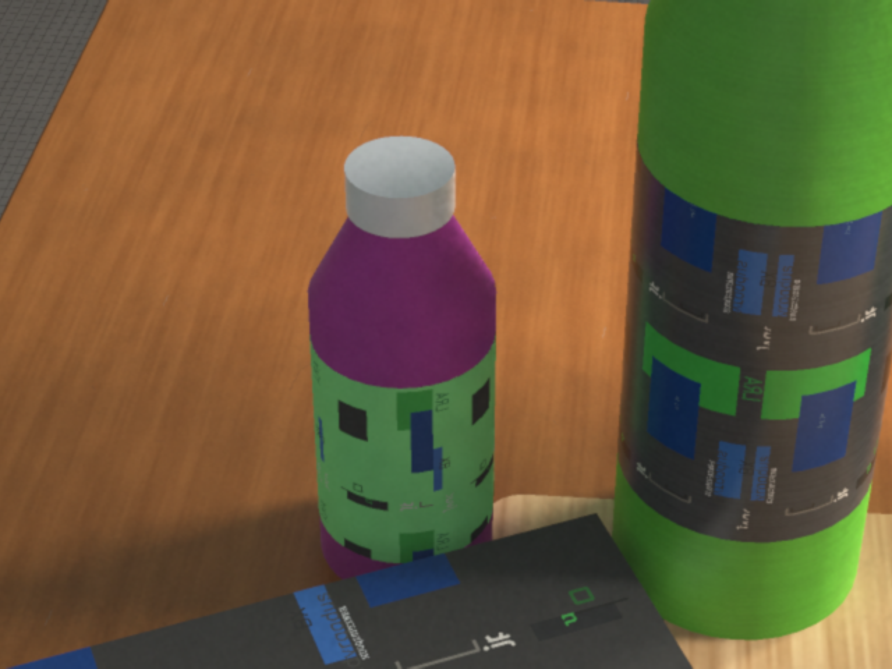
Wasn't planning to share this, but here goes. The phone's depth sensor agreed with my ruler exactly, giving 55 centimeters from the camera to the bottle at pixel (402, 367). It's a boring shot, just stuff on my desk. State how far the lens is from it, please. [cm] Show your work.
Distance = 55.0 cm (as stated)
No estimate is needed, so the answer is 55.0 cm.
